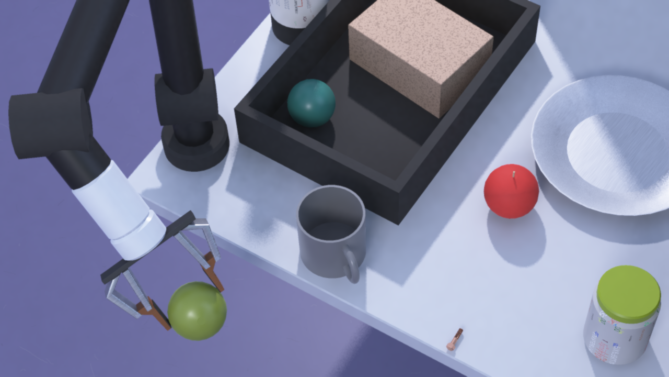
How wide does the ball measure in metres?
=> 0.06 meters
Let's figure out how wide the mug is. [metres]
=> 0.08 meters
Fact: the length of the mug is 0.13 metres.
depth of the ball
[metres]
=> 1.85 meters
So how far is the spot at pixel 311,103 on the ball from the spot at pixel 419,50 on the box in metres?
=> 0.19 meters
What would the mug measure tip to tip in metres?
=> 0.13 meters
